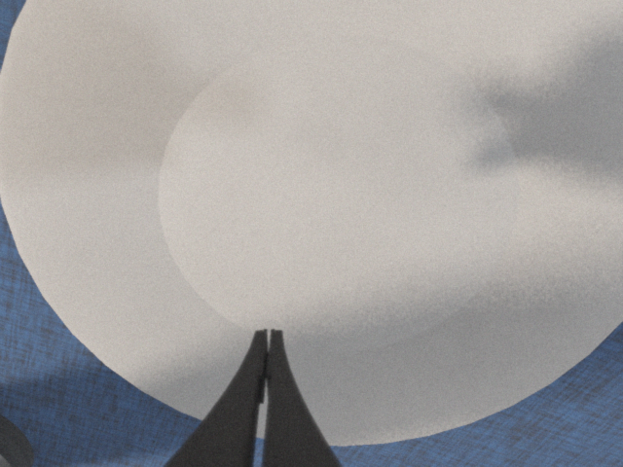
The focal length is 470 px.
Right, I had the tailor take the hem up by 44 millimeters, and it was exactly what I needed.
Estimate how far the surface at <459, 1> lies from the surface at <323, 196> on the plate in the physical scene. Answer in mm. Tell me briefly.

The distance is about 80 millimeters.

